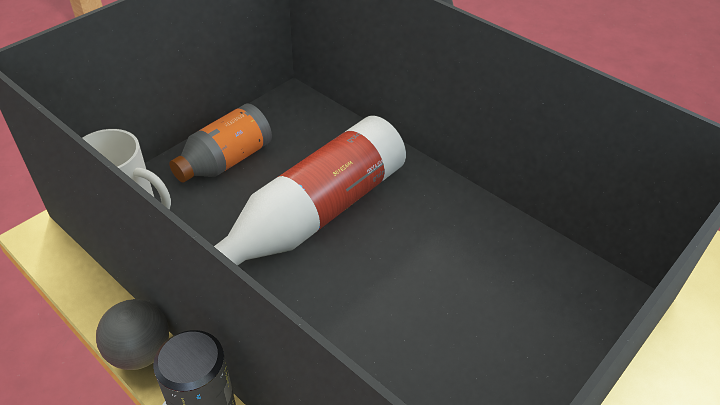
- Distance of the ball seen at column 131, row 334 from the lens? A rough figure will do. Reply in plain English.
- Its depth is about 24 inches.
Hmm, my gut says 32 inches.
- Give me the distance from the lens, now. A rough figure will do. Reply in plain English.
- About 24 inches from the camera.
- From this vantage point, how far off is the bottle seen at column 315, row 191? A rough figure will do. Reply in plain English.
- 28 inches or so.
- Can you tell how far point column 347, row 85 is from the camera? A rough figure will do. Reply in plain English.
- Roughly 36 inches.
